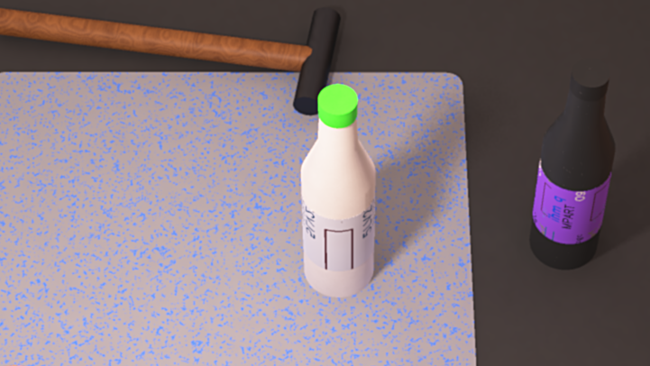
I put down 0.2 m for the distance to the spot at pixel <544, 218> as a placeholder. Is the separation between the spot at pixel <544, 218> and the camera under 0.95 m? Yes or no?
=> No.
